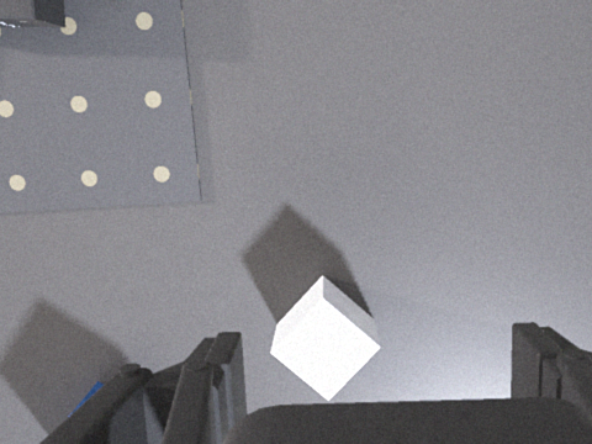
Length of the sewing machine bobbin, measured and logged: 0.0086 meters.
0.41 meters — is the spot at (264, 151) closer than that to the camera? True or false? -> True
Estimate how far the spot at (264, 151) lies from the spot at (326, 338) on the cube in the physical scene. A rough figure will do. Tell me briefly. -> That's roughly 0.09 meters.
